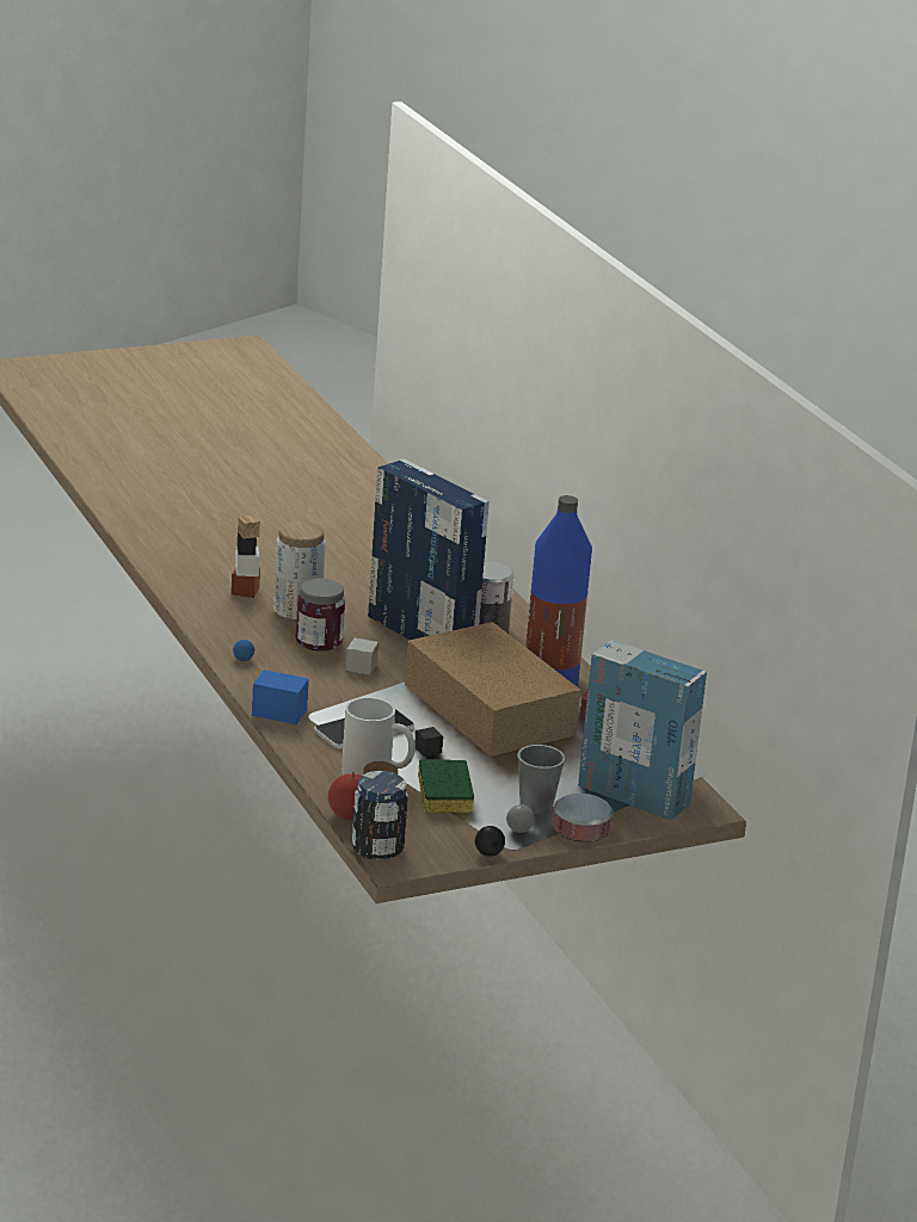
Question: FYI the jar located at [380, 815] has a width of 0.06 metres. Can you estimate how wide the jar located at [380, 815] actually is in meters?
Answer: 0.06 metres

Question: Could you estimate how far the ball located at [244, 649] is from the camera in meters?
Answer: 3.77 metres

